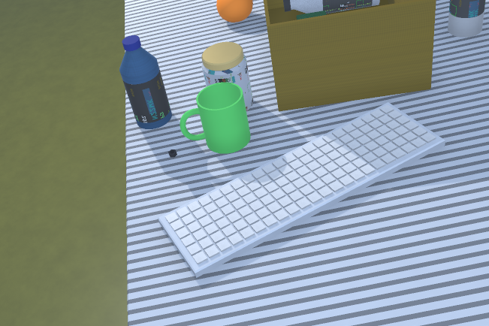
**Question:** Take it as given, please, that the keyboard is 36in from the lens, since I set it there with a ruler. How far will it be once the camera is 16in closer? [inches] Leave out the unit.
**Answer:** 20

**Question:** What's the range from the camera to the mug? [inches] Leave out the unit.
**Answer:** 38.8

